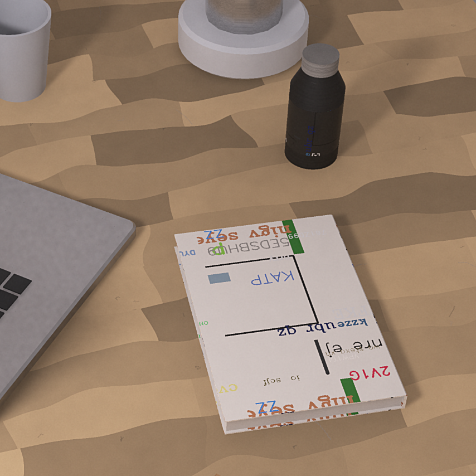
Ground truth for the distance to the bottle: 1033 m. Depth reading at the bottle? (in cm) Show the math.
1033 m can't be right, so I'll go by the picture.
Actual size ≈ 11.0 cm
Edges: (309, 168), (321, 43)
Size in pixels = √((321 − 309)² + (168 − 43)²) = 126 px
Focal length ≈ 1240 px
Distance = focal length × actual size / size in pixels = 1240 × 11.0 / 126 = 108.3 cm
